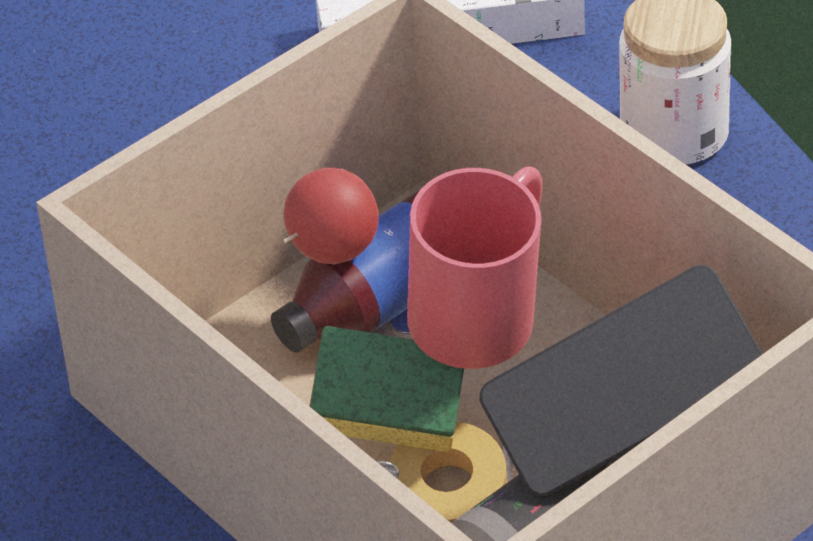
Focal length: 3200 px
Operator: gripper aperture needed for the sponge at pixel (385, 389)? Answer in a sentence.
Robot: The sponge at pixel (385, 389) has a width of 0.09 m.
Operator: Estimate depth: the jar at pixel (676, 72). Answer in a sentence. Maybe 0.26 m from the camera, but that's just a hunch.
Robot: The depth of the jar at pixel (676, 72) is 2.11 m.
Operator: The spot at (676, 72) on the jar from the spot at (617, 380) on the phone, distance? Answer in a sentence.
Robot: In the real scene, the spot at (676, 72) on the jar and the spot at (617, 380) on the phone are separated by 0.31 m, point to point.
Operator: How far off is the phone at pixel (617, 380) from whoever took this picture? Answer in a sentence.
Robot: The phone at pixel (617, 380) has a depth from the camera of 1.87 m.
